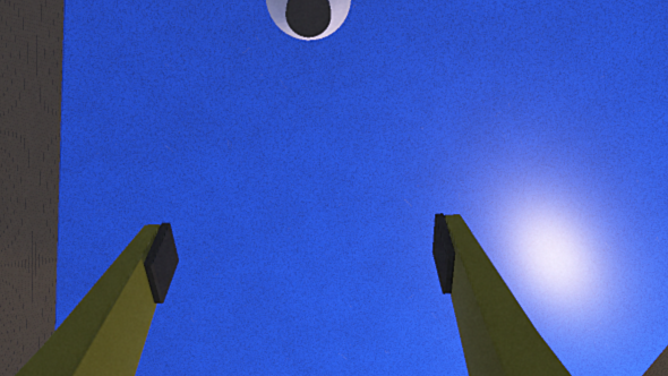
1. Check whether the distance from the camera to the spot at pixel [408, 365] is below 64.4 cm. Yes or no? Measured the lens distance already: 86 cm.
No
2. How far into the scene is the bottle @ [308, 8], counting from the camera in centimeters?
~40.5 cm
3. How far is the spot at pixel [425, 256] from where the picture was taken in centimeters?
~74.5 cm
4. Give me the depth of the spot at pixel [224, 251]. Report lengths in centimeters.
~72.8 cm
